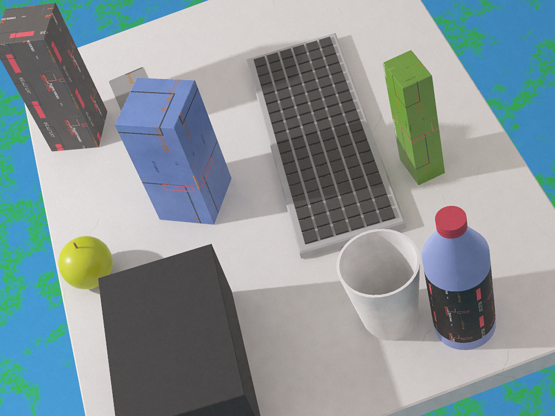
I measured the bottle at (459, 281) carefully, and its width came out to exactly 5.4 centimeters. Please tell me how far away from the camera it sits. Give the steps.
Actual span = 5.4 cm, as given
Edges: (426, 282), (491, 273)
Span in the image = √((491 − 426)² + (282 − 273)²) = 66 px
Focal length ≈ 1050 px
Distance from the camera = focal length × actual span ÷ span in the image = 1050 × 5.4 ÷ 66 = 85.9 cm
